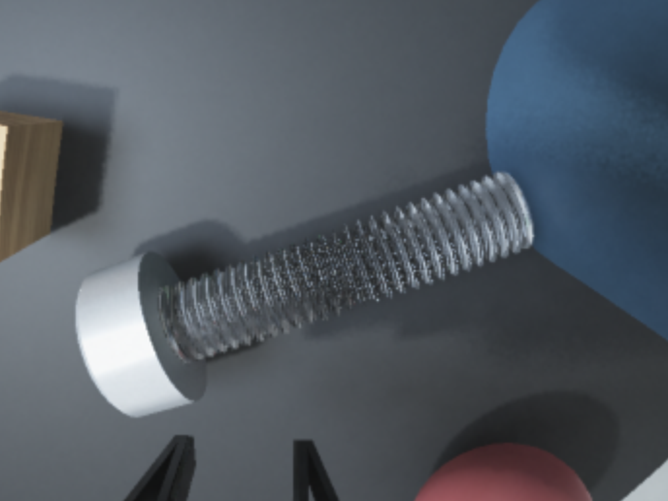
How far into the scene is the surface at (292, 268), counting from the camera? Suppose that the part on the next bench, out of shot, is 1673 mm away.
Approximately 123 mm.
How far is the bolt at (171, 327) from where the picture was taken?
It's roughly 121 mm from the lens.
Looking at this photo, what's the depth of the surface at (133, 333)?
Looks like 111 mm.
